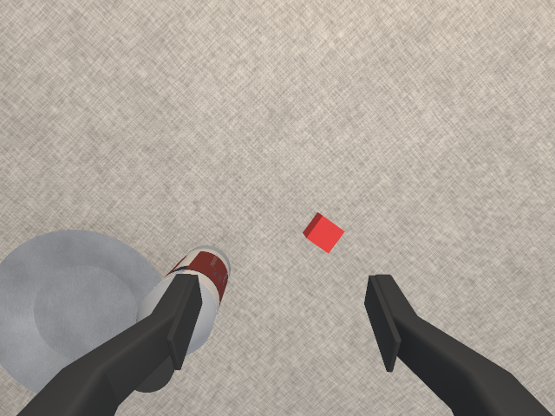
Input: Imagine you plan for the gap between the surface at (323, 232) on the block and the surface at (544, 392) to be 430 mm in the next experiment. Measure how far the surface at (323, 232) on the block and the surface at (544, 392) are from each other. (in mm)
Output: 377 mm
